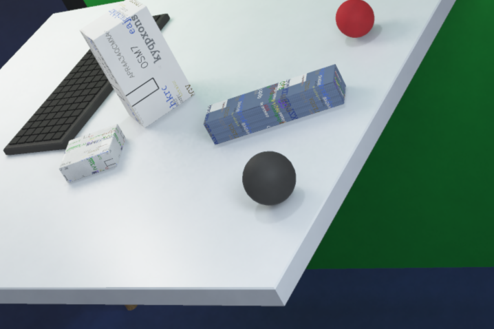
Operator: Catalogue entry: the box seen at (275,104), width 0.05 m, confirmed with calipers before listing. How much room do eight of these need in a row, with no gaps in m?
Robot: 0.4 m
